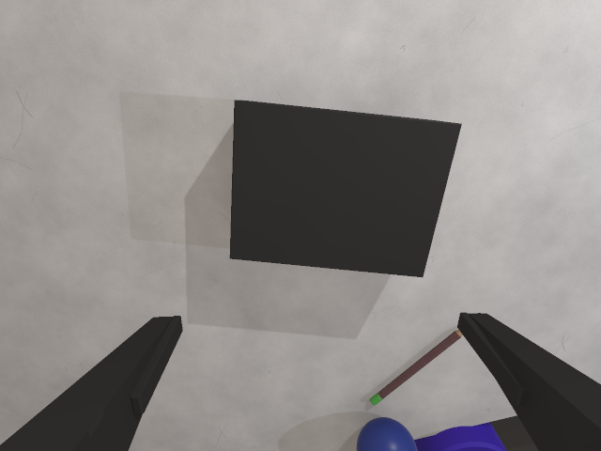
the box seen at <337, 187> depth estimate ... 21.2 cm
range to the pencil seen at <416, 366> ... 31.1 cm
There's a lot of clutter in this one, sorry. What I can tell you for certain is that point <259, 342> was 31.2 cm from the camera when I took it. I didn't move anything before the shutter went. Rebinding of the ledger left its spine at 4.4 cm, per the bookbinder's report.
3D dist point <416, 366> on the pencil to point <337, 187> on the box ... 20.3 cm
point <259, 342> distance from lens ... 31.2 cm
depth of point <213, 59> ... 23.1 cm
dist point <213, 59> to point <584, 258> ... 33.2 cm
